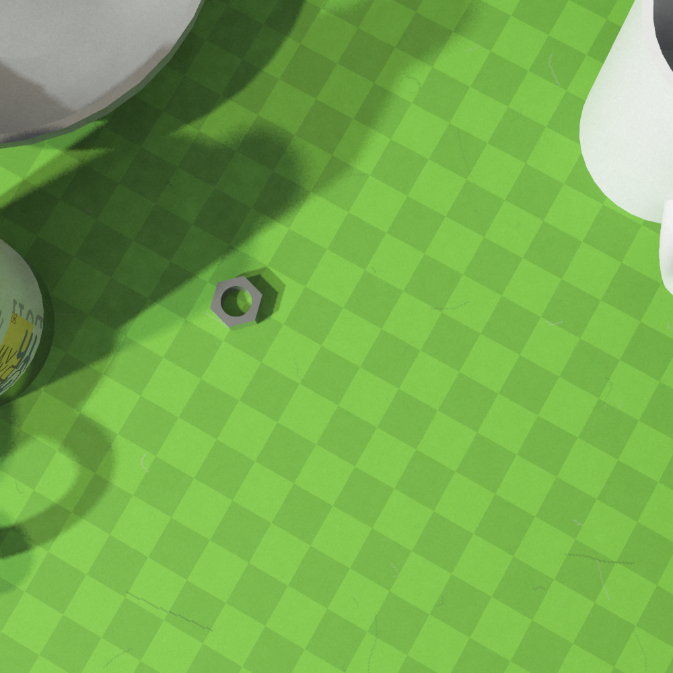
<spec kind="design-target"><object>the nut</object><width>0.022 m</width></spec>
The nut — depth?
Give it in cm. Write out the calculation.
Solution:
Real span: about 2.0 cm
Opposite edges: (217, 283), (257, 323)
Span in pixels = sqrt((257 - 217)^2 + (323 - 283)^2) = 57 px
Focal length: about 1230 px
Depth = focal length * real span / span in pixels = 1230 * 2.0 / 57 = 43.2 cm
